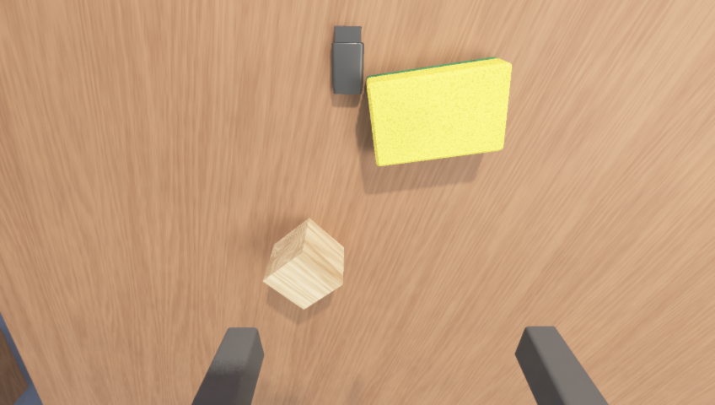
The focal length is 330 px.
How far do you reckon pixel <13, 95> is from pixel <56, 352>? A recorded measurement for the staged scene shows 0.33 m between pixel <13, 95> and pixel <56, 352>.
From what you told me, 0.33 m.
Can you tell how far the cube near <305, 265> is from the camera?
That's 0.264 m.
